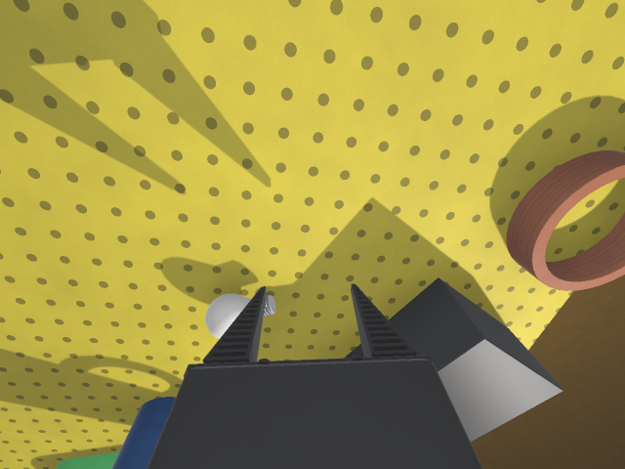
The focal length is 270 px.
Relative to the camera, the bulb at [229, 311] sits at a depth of 177 mm.
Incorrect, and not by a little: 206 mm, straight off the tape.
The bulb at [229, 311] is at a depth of 206 mm.
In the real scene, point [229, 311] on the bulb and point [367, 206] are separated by 131 mm, point to point.
